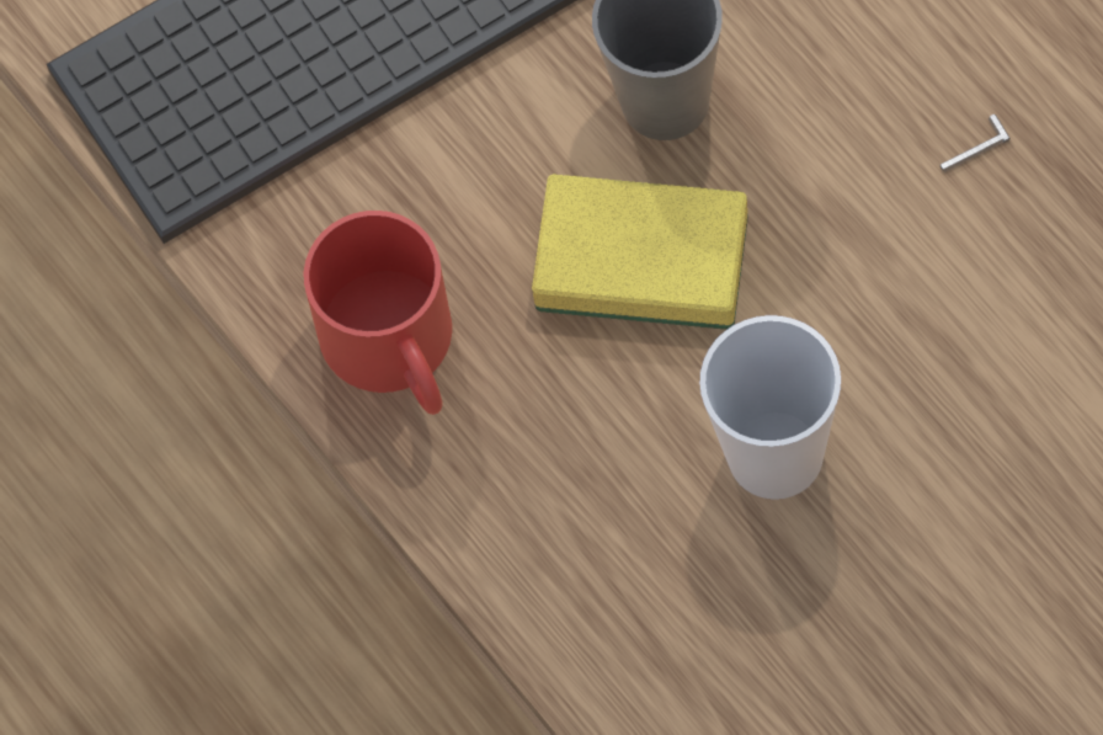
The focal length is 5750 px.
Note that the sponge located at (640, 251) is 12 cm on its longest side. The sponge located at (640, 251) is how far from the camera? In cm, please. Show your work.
Actual size ≈ 12.0 cm (given)
Opposite edges: (538, 242), (741, 261)
Size in pixels = √((741 - 538)² + (261 - 242)²) = 204 px
Distance = focal length × actual size / size in pixels = 5750 × 12.0 / 204 = 338.2 cm
